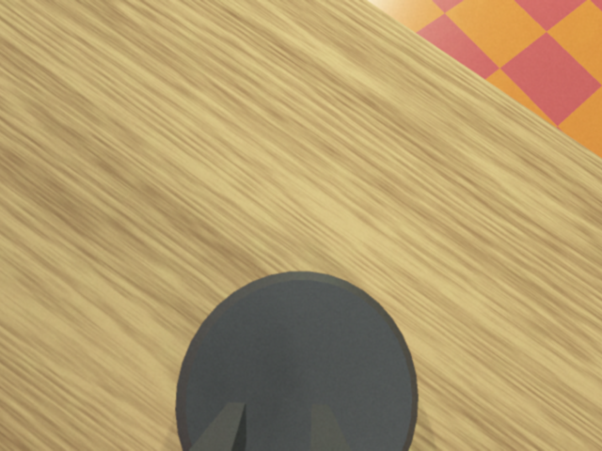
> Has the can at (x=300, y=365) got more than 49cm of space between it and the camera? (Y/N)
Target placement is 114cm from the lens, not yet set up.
N.
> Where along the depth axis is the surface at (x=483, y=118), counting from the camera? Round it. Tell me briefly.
The surface at (x=483, y=118) sits about 22cm away.
